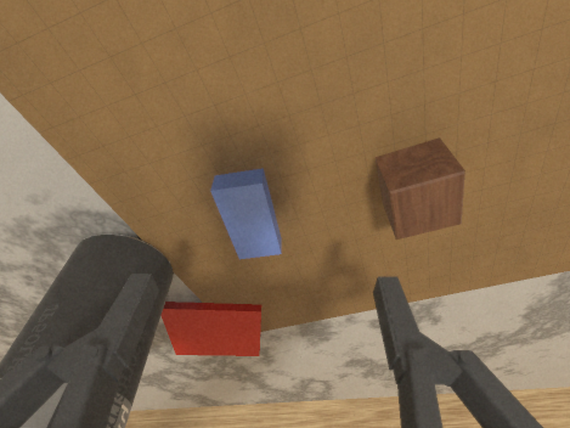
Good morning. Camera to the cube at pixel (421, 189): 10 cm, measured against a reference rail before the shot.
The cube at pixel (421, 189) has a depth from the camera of 10 cm.
